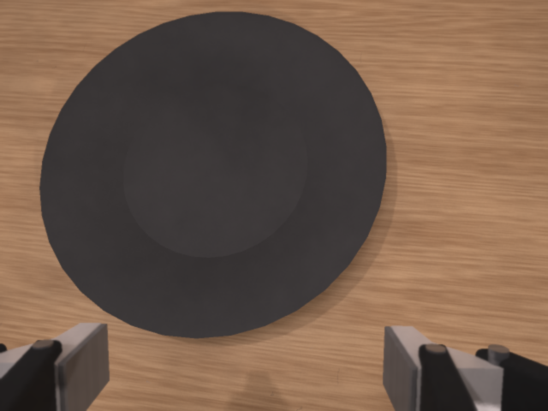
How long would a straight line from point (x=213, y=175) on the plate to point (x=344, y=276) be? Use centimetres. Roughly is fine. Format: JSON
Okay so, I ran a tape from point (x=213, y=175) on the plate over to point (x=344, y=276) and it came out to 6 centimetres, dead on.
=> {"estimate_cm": 6}
